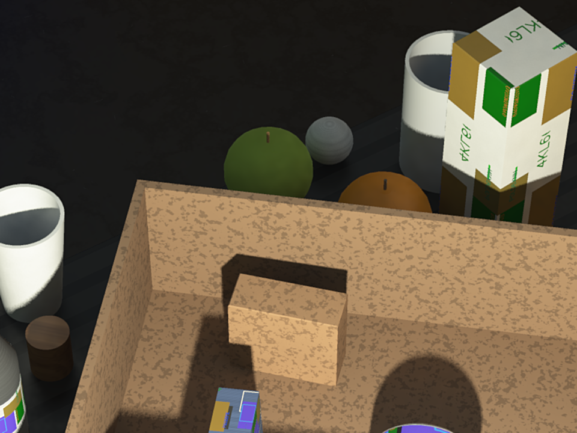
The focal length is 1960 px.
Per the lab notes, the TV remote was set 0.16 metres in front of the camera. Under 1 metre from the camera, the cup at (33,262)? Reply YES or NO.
NO

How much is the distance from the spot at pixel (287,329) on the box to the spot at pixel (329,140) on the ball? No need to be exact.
0.2 metres

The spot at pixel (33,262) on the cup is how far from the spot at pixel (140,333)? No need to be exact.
0.1 metres

